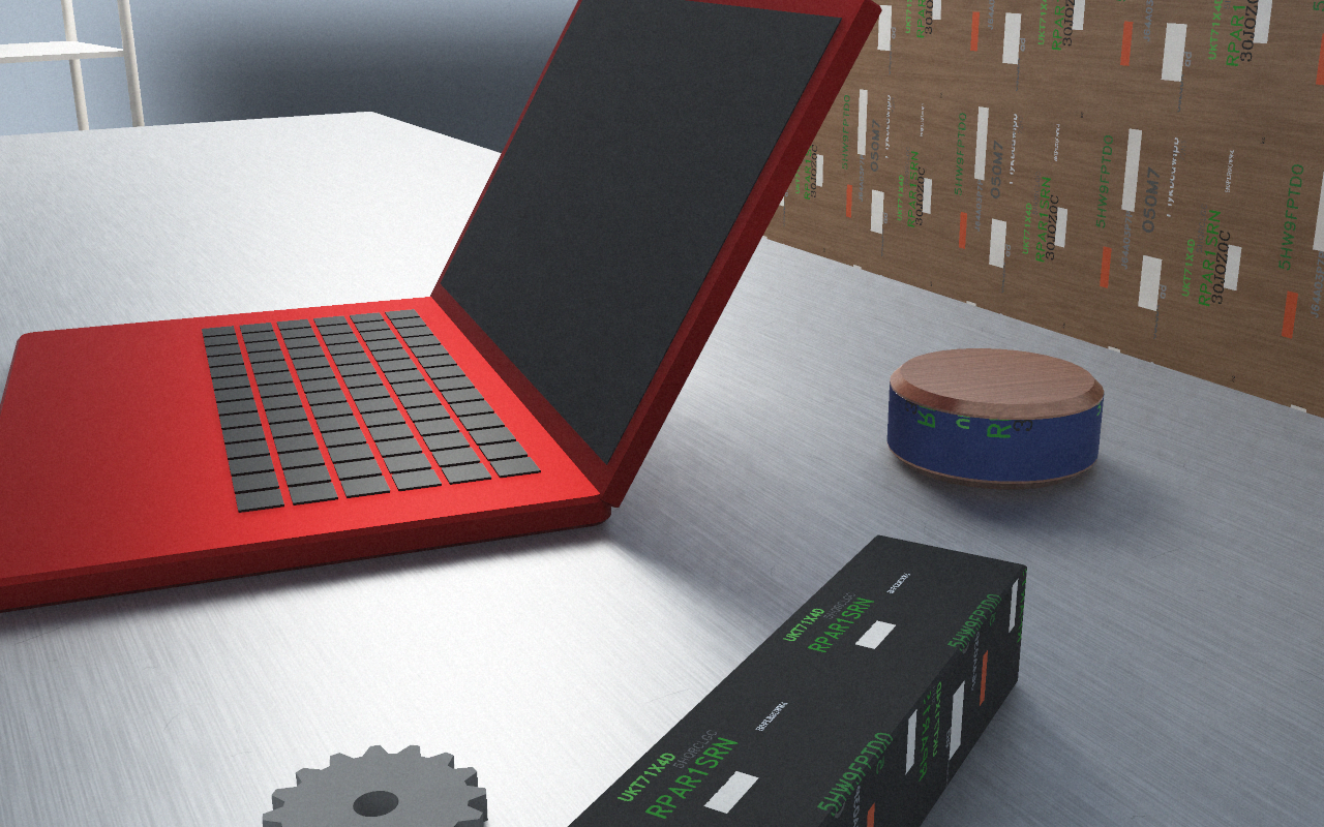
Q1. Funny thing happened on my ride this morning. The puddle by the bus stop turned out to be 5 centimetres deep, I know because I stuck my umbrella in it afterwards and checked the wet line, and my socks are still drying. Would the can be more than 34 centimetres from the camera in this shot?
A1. yep

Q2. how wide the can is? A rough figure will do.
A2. 8 centimetres

